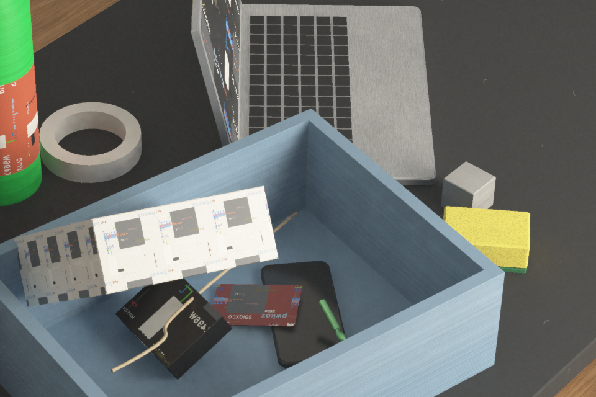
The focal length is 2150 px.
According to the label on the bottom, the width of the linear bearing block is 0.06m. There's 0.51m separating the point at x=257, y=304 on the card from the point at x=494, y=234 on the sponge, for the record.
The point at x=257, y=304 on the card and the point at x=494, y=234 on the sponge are 0.51m apart.
